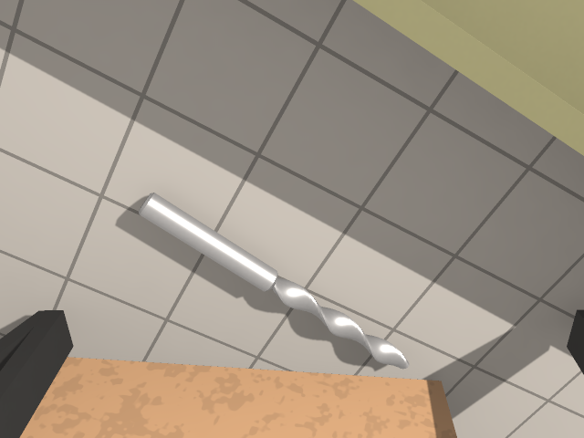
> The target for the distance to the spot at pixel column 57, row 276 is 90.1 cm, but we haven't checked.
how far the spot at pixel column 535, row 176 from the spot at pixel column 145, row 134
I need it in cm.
Around 6.6 cm.
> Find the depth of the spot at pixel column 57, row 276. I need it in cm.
Around 10.3 cm.
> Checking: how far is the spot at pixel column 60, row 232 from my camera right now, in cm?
Around 9.8 cm.
